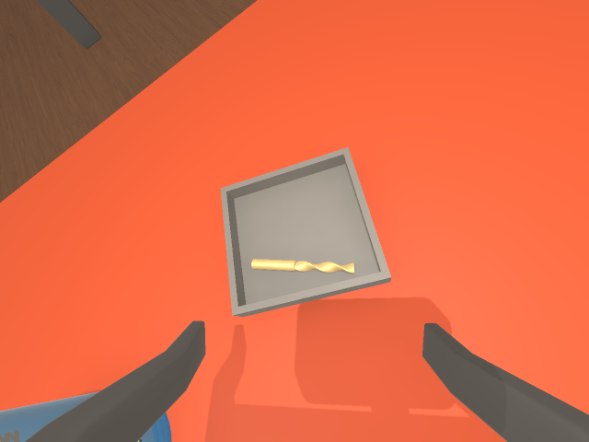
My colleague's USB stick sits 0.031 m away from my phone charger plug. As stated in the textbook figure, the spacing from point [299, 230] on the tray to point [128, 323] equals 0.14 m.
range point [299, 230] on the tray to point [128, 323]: 0.14 m
